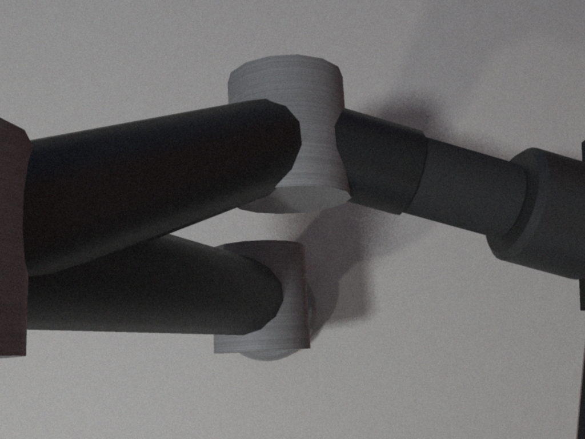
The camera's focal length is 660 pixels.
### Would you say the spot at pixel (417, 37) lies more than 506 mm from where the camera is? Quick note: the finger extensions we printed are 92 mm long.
Yes

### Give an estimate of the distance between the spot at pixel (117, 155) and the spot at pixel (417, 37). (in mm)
468 mm

